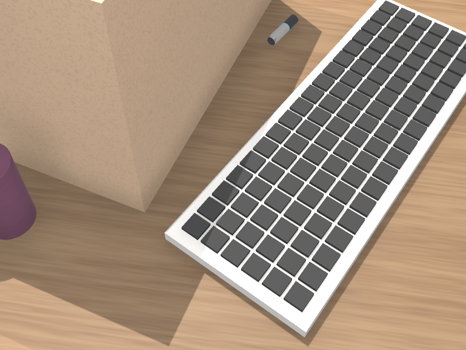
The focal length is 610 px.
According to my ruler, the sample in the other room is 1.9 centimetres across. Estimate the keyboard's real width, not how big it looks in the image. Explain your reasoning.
Depth ≈ 52.8 cm
Opposite edges: (277, 109), (400, 192)
Span in pixels = sqrt((400 - 277)^2 + (192 - 109)^2) = 148 px
True span = depth * span in pixels / focal length = 52.8 * 148 / 610 = 12.8 cm
